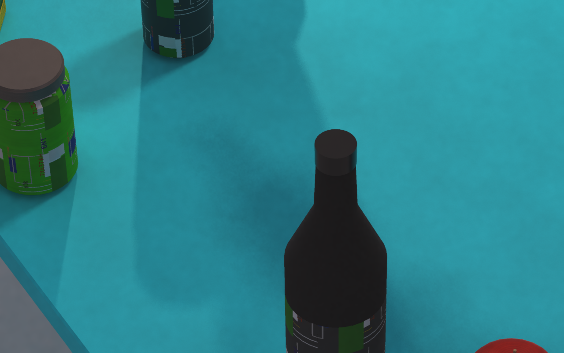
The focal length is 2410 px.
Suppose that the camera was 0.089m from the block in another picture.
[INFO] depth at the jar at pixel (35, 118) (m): 2.02
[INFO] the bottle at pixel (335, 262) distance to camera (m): 1.74
